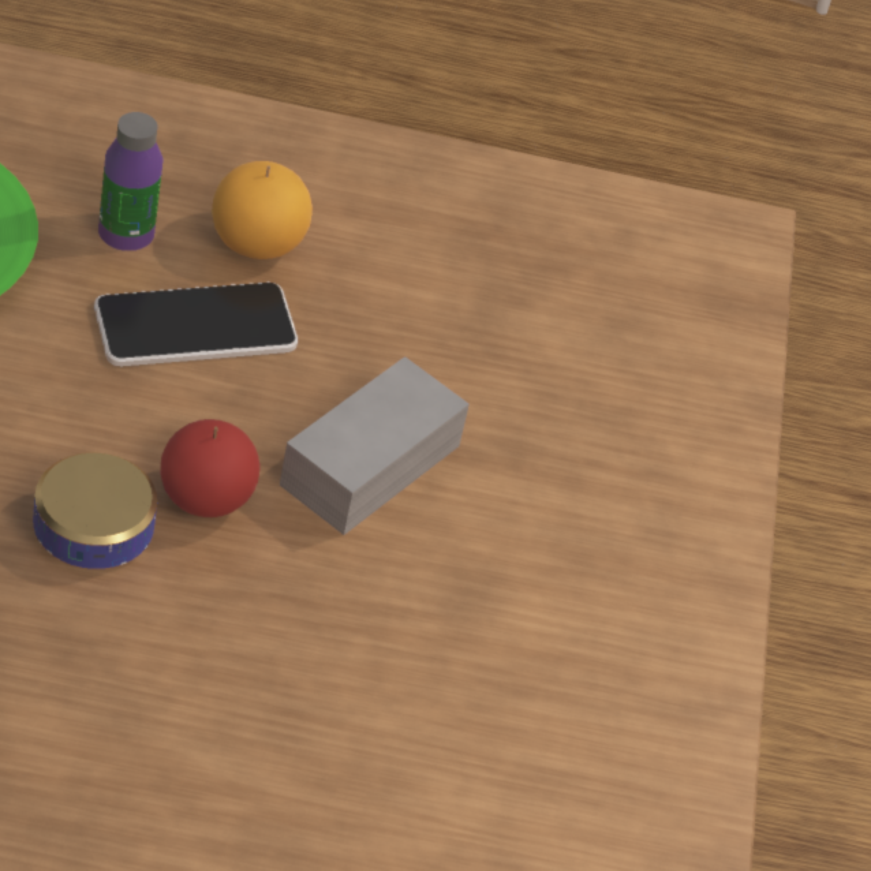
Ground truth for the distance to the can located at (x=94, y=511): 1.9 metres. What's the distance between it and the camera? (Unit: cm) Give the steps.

Distance from the camera: about 190.0 cm (your figure)
So the depth is 190.0 cm.
